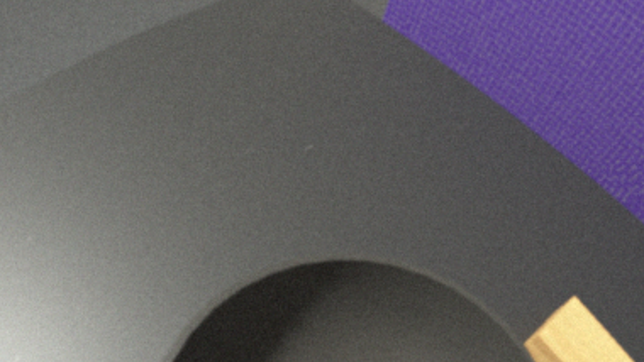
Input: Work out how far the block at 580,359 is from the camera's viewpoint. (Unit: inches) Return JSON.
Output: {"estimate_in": 8.3}
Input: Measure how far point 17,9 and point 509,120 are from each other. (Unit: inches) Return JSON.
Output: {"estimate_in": 76}
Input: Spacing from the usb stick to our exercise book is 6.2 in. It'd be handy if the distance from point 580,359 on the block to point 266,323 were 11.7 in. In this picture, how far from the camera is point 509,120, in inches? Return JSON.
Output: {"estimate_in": 13.5}
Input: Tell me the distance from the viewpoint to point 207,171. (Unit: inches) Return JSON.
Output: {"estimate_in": 10.5}
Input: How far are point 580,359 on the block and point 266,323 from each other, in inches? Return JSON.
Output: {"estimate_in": 5.9}
